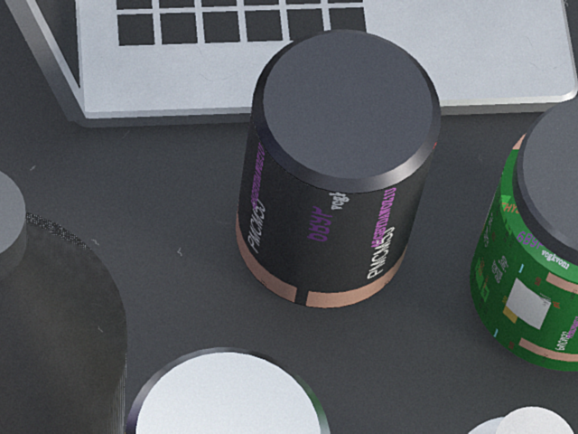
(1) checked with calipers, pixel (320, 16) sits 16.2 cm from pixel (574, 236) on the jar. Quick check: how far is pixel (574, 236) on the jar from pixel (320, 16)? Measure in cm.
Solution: 16.2 cm
